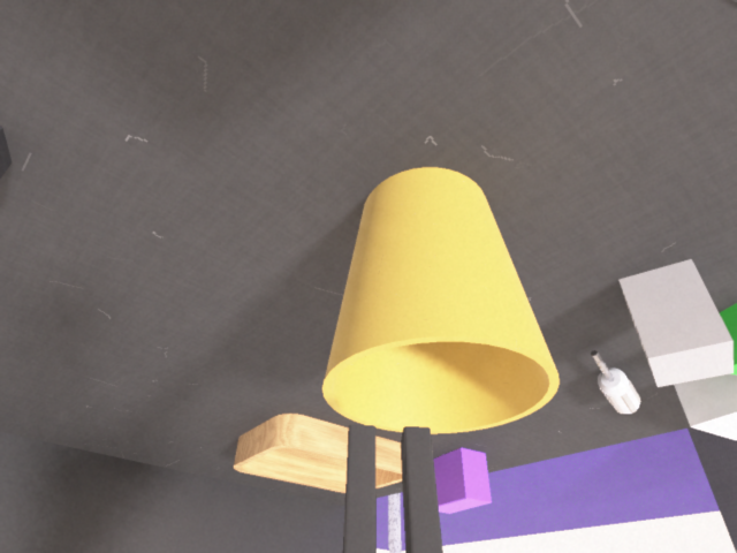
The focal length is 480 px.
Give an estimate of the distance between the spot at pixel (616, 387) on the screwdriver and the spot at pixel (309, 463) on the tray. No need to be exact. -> 33 cm or so.
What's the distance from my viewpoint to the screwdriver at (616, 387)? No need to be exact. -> Estimated at 33 cm.
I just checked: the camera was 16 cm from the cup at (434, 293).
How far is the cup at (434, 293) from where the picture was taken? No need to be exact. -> Depth: 16 cm.
